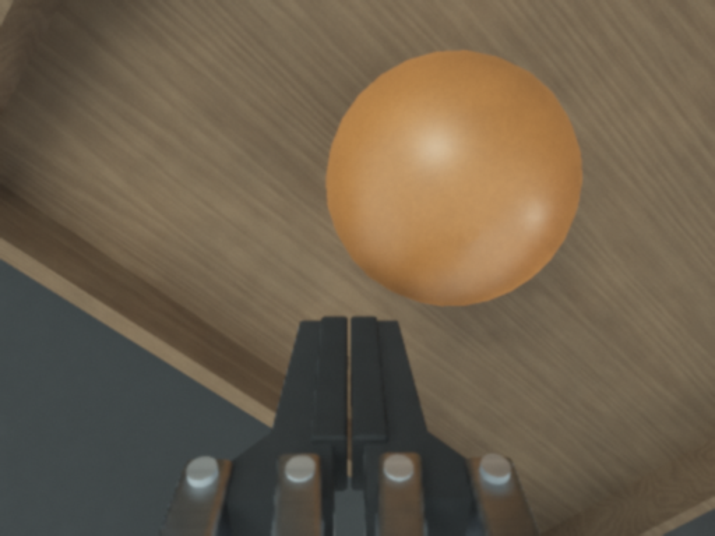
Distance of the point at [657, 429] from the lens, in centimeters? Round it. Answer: 19 centimetres
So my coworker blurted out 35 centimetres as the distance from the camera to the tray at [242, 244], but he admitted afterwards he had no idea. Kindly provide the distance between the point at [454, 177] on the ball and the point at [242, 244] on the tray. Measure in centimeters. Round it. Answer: 9 centimetres
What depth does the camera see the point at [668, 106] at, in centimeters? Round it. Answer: 13 centimetres
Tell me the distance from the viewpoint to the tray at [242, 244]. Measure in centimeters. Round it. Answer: 15 centimetres
